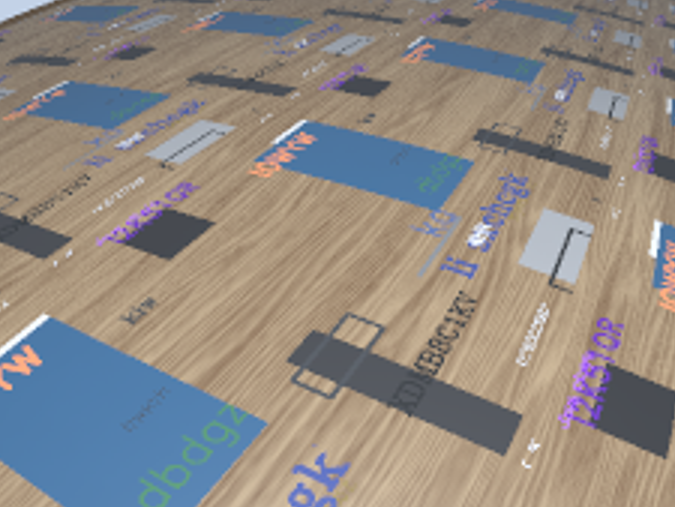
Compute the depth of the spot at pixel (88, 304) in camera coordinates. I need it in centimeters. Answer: 35.5 cm
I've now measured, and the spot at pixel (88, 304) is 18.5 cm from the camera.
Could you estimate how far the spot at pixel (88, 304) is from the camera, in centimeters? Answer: 18.5 cm
